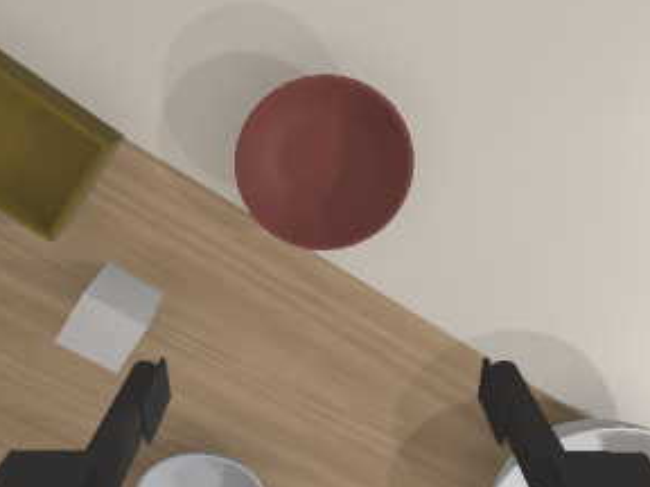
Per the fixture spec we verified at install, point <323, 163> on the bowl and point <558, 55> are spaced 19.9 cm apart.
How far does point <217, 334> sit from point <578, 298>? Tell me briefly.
Straight line: 34.7 cm.
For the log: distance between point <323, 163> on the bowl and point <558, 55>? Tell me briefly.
It comes to 19.9 cm.
